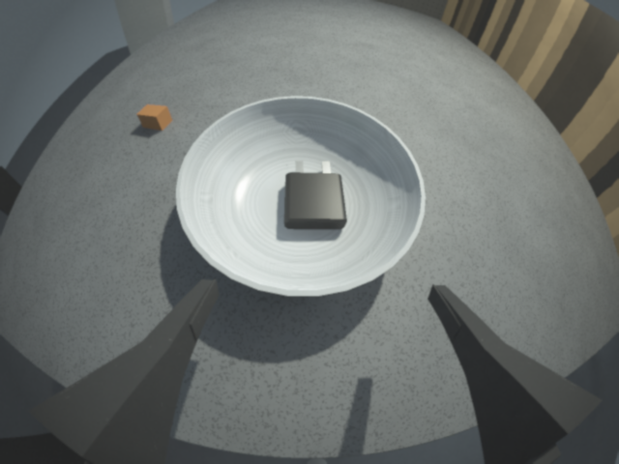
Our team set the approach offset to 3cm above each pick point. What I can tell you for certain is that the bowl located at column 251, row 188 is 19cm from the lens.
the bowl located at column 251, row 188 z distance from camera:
19cm
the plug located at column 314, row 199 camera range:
17cm
